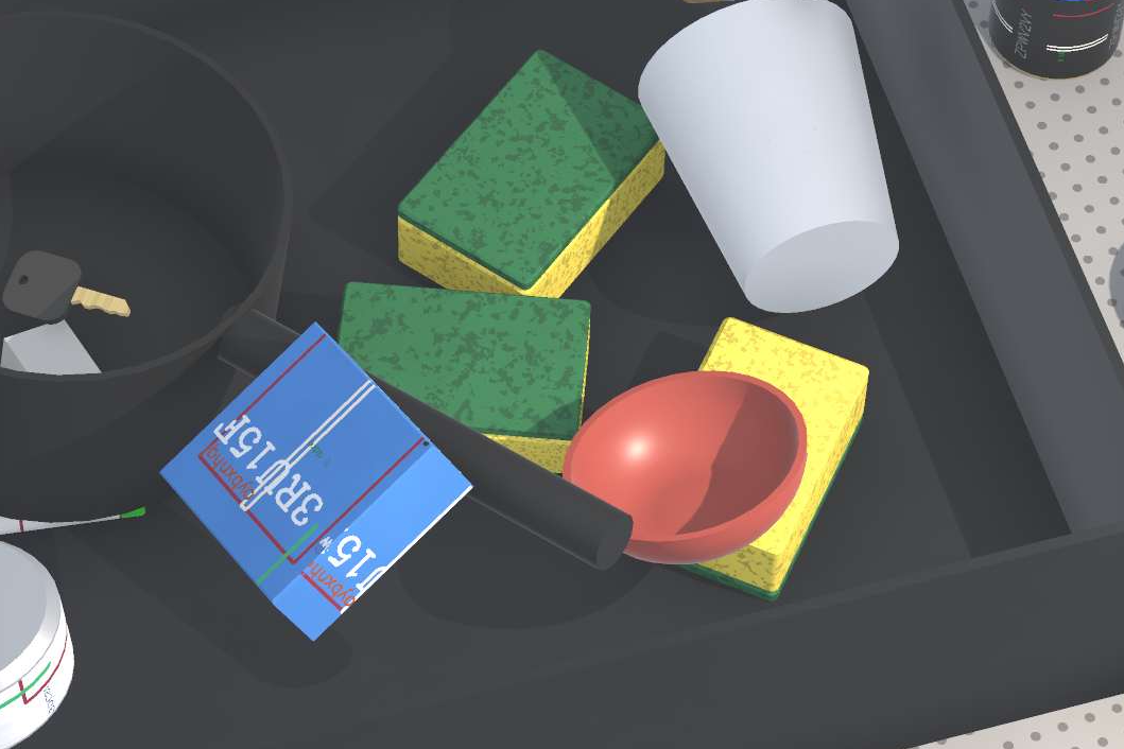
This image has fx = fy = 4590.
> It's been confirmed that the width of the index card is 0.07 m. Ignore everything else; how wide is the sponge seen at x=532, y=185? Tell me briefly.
0.07 m wide.
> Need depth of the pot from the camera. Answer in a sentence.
Its depth is about 1.78 m.
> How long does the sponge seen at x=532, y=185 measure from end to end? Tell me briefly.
Around 0.1 m, longest side.
